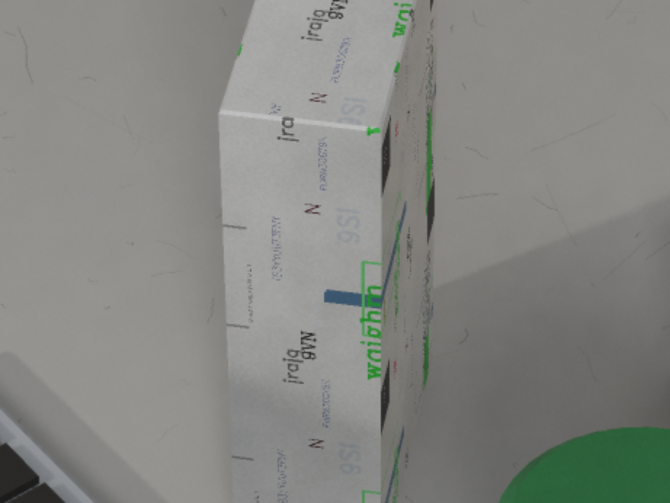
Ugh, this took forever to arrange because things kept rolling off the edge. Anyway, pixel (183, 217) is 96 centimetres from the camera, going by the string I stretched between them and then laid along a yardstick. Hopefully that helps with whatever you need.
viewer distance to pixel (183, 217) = 96 centimetres
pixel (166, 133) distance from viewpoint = 99 centimetres
